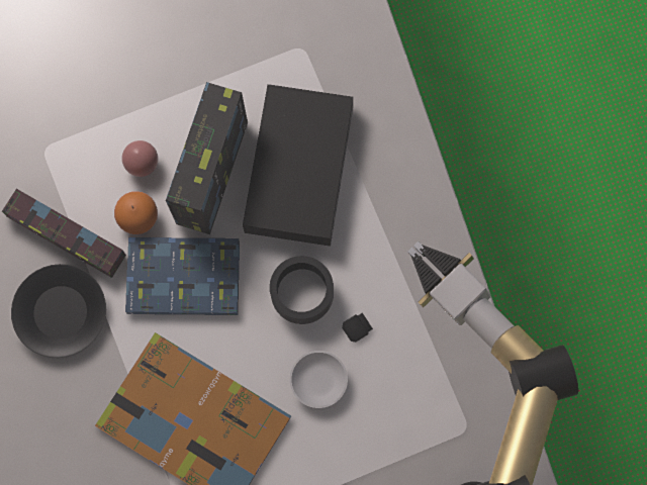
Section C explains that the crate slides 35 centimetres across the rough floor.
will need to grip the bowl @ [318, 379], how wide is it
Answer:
9 centimetres.
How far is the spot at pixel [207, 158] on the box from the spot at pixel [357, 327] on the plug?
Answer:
35 centimetres.
